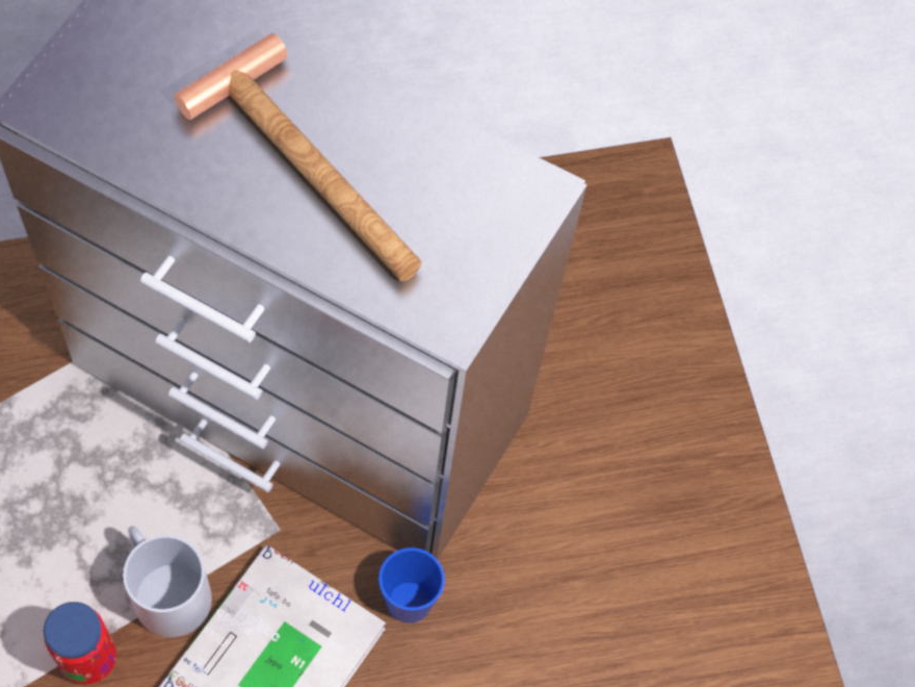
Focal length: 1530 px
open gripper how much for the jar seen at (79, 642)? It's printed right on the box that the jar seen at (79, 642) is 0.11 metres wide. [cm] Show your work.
Real span ~ 11.0 cm, as given
There's nothing to calculate: the width is 11.0 cm.
